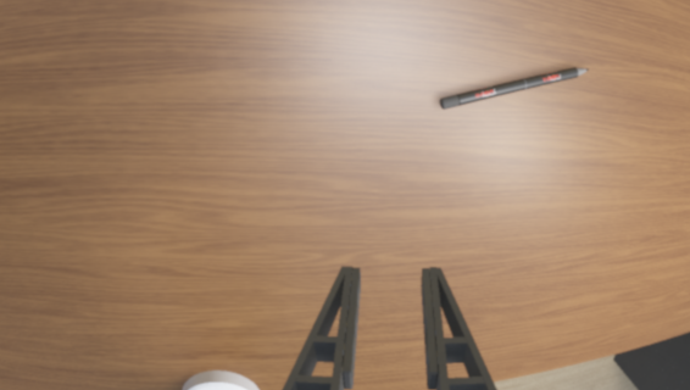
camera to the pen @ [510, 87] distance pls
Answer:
Approximately 355 millimetres
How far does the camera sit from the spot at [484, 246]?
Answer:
Approximately 433 millimetres
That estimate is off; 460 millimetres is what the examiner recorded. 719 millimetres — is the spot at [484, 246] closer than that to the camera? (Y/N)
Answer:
Y
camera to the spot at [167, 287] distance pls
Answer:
Approximately 423 millimetres
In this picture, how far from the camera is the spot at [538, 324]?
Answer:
Approximately 531 millimetres
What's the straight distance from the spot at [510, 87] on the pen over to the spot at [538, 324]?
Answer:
Approximately 320 millimetres
